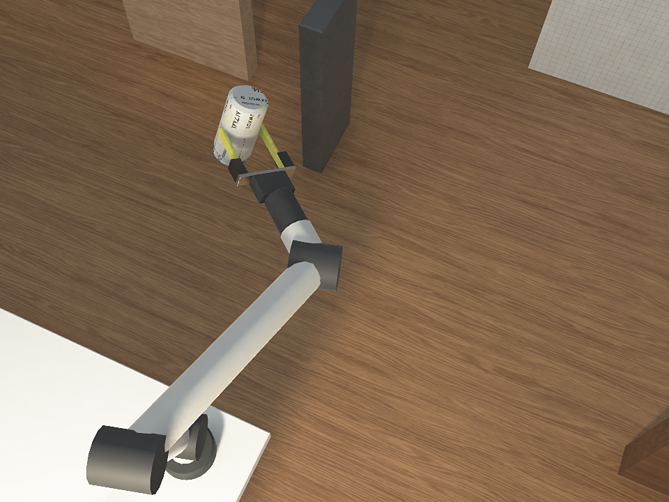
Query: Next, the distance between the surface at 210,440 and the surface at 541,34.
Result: 69.7 inches
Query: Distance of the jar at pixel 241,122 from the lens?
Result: 48.4 inches
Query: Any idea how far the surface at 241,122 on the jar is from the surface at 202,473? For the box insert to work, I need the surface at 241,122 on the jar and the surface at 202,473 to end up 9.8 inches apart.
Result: 23.1 inches
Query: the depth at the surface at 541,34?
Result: 93.4 inches
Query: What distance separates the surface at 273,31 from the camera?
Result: 101.2 inches
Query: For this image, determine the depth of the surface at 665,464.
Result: 66.3 inches
